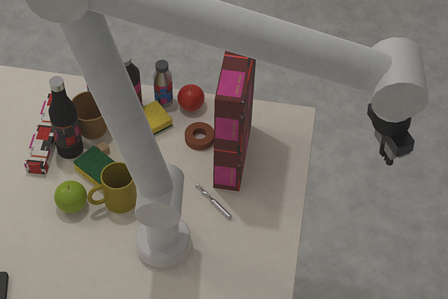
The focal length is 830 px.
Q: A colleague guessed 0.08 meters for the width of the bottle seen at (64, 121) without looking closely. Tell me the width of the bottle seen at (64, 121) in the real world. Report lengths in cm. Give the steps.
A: Depth ≈ 180.2 cm
Edges: (50, 120), (77, 114)
Span in the image = √((77 − 50)² + (120 − 114)²) = 28 px
True span = depth × span in the image ÷ focal length = 180.2 × 28 ÷ 830 = 6.1 cm
